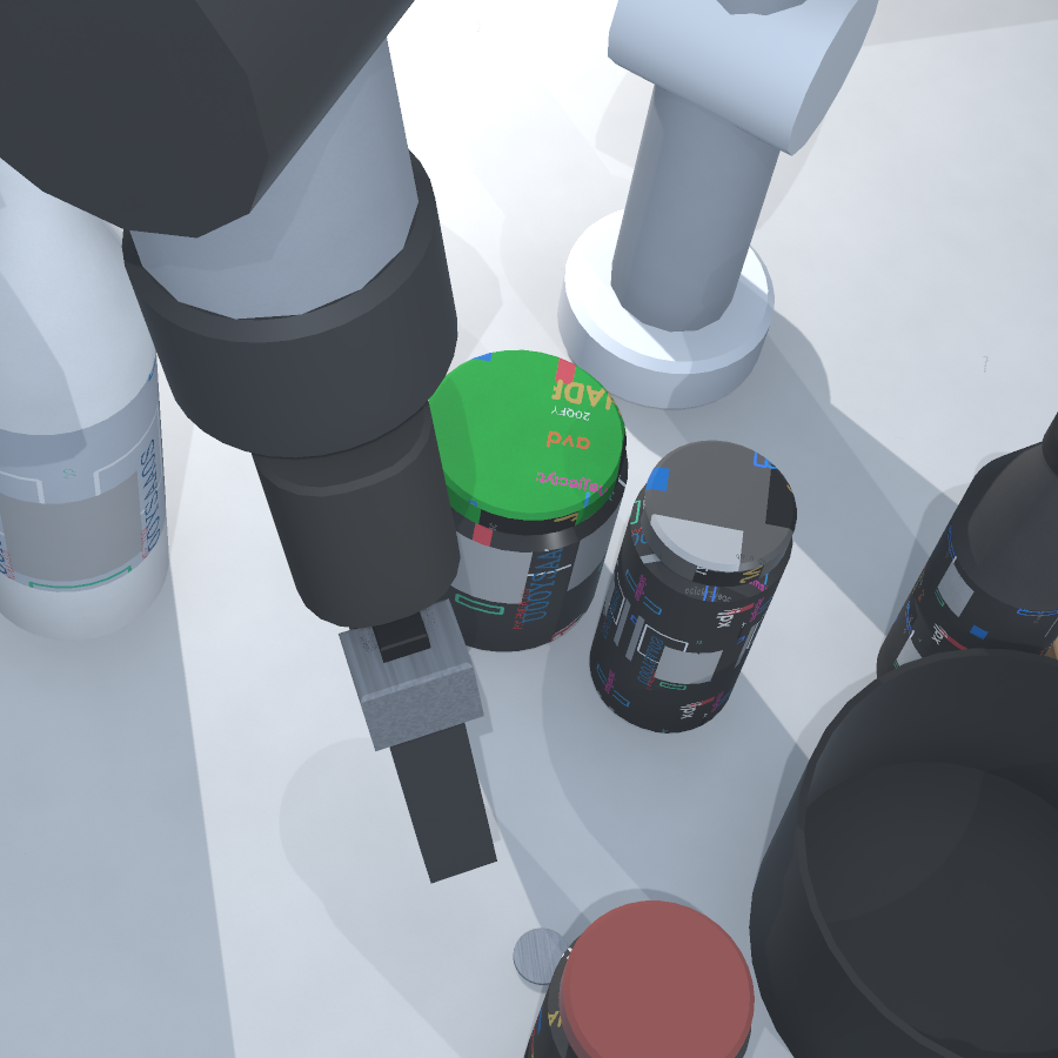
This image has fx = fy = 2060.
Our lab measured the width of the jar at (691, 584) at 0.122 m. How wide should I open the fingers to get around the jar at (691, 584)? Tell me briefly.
In reality, the jar at (691, 584) is 0.122 m wide.
